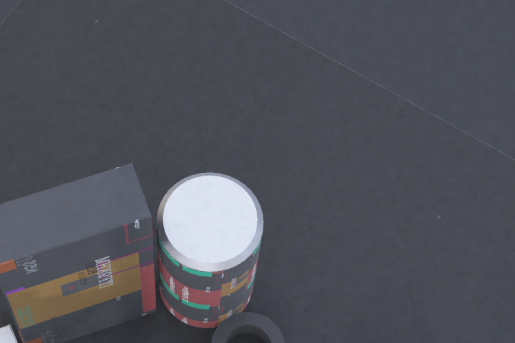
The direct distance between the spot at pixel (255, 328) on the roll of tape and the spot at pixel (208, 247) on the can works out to 4 inches.
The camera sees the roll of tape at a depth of 32 inches.
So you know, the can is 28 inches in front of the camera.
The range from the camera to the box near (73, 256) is 27 inches.
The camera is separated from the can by 28 inches.
